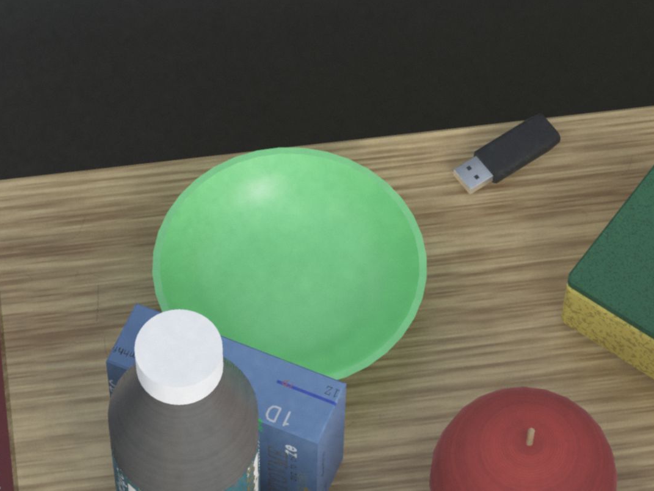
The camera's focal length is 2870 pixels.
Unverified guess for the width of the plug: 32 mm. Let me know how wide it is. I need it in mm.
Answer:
16
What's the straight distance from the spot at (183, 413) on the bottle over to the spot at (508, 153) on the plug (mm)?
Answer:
265
